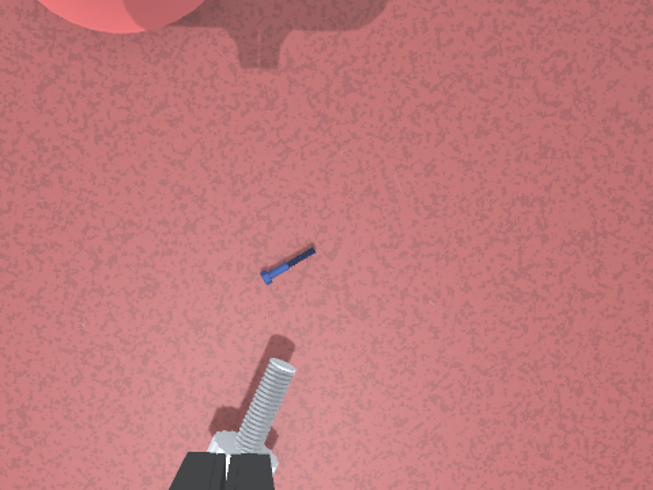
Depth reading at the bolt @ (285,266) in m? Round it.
0.41
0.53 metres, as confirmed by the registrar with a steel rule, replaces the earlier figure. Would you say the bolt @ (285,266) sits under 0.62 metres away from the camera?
yes
